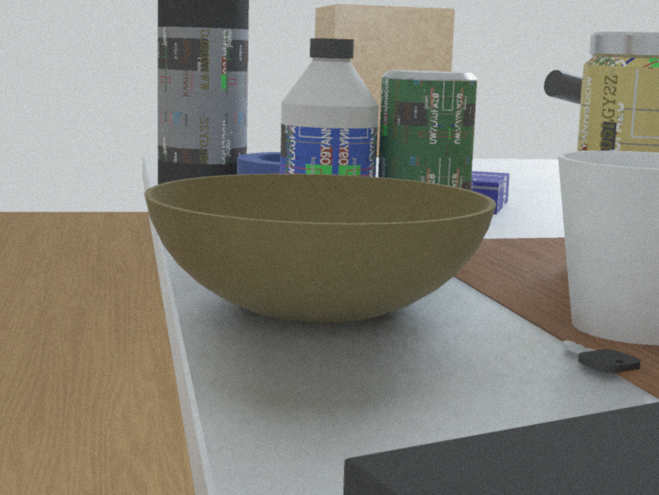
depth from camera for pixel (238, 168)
83.1 centimeters

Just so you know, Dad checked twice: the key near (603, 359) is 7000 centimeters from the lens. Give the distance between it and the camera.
Roughly 46.3 centimeters. The 7000 centimeters figure must have the wrong number or unit.

